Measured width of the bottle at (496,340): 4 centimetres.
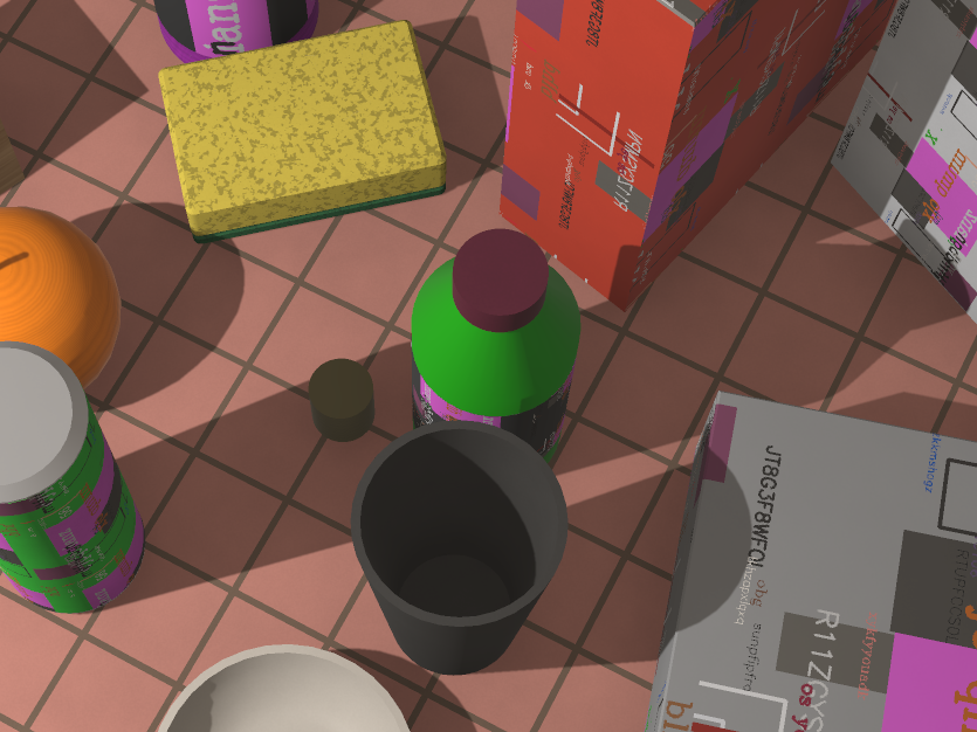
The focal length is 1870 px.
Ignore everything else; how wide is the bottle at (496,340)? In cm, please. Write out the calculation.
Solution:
True size = 4.0 cm (as stated)
There's nothing to calculate: the width is 4.0 cm.
